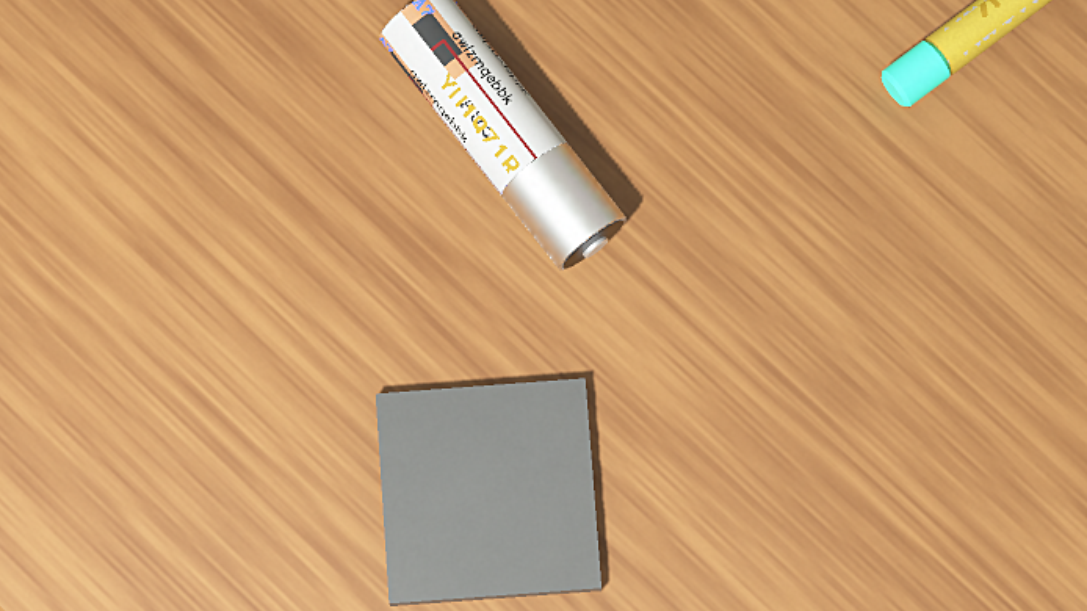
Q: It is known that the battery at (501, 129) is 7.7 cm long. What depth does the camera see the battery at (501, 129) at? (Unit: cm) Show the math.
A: True span = 7.7 cm (given)
Edges: (407, 7), (597, 250)
Apparent span = √((597 − 407)² + (250 − 7)²) = 308 px
Focal length ≈ 3650 px
Distance from the camera = focal length × true span / apparent span = 3650 × 7.7 / 308 = 91.2 cm
